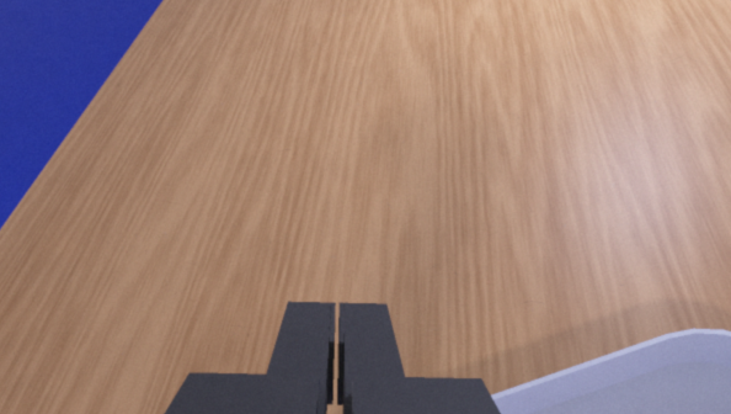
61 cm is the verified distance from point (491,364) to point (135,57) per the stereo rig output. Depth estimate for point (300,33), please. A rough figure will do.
66 cm
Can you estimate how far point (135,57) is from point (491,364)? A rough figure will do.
61 cm
